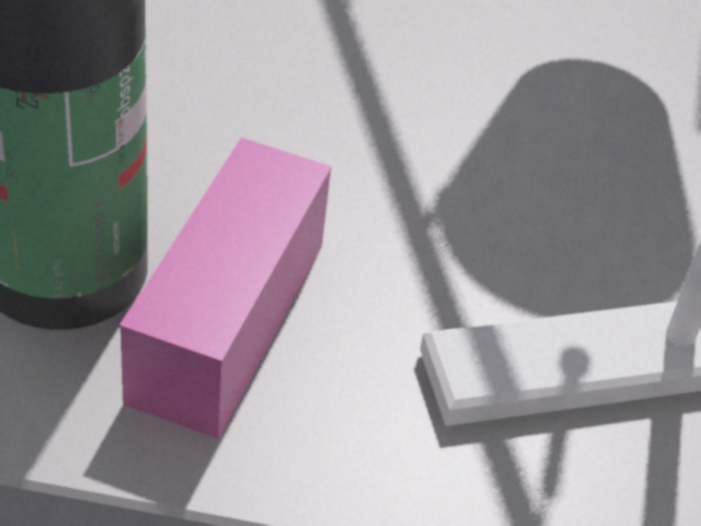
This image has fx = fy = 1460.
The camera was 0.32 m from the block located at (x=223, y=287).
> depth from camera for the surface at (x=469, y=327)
around 0.36 m
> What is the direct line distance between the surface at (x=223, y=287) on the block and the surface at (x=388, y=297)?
around 0.05 m
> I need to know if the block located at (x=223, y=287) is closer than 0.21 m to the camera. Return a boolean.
false
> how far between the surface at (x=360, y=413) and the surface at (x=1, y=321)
around 0.09 m
